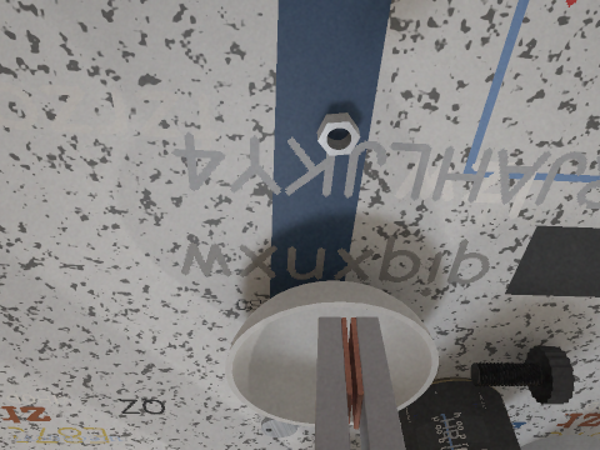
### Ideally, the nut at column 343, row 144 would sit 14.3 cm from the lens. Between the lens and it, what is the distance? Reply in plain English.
About 17.5 cm from the camera.

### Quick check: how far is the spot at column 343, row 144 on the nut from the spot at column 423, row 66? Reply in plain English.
3.7 cm

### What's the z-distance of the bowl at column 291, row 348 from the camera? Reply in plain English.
Looks like 24.8 cm.

